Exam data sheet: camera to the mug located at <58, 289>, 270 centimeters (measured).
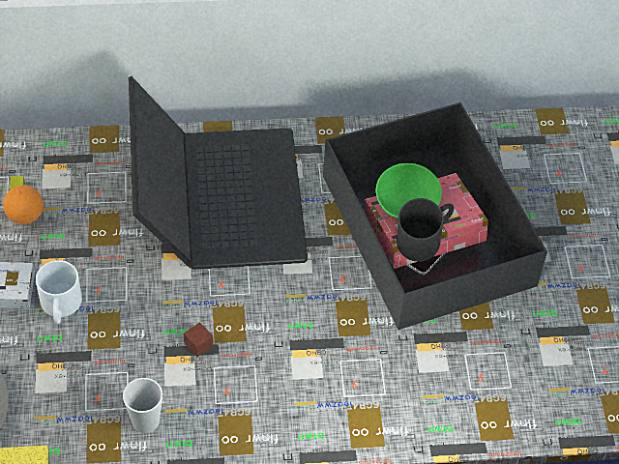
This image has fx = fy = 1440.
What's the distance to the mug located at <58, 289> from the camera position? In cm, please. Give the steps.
Distance from the camera = 270.0 cm (your figure)
There's nothing to calculate: the depth is 270.0 cm.
